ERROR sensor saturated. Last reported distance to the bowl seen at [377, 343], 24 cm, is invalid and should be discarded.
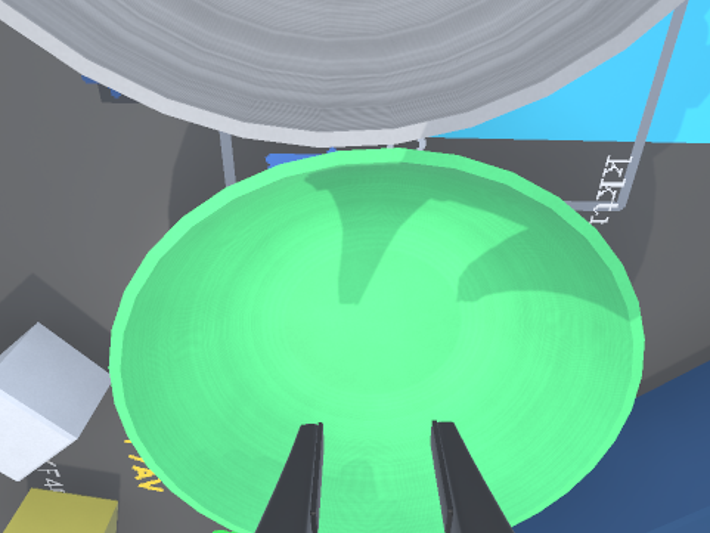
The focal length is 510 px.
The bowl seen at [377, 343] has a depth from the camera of 18 cm.
